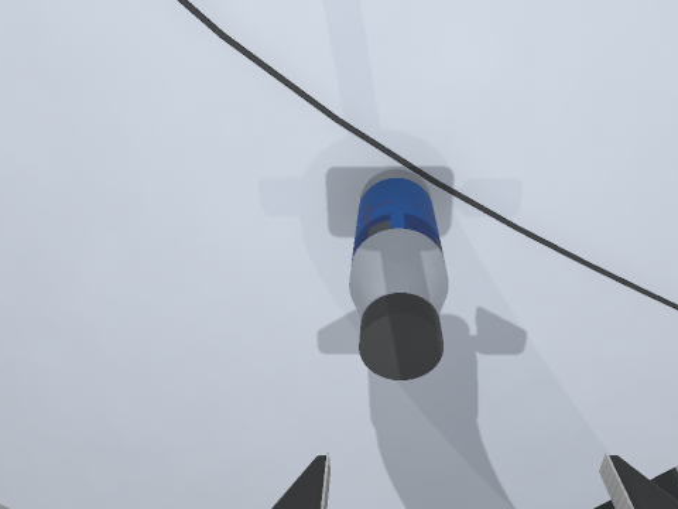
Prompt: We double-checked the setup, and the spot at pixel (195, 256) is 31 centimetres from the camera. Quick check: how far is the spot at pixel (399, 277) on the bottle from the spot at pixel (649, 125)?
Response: Straight line: 17.7 centimetres.

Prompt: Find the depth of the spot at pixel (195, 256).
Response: That's 31 centimetres.

